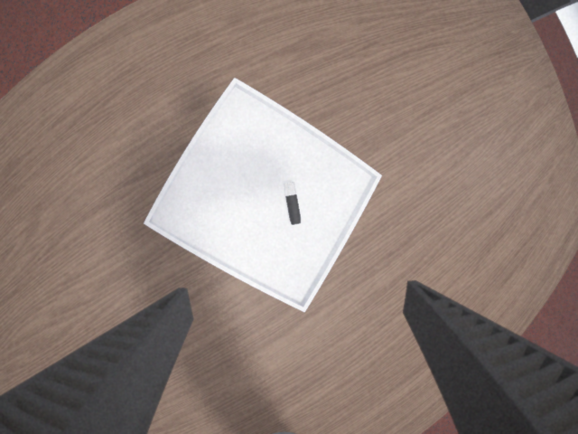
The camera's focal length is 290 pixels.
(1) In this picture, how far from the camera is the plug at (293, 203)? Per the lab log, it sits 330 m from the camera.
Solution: That 330 m doesn't fit this picture. I'd estimate 333 mm.
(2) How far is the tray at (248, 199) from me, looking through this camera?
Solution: Somewhere near 334 mm.
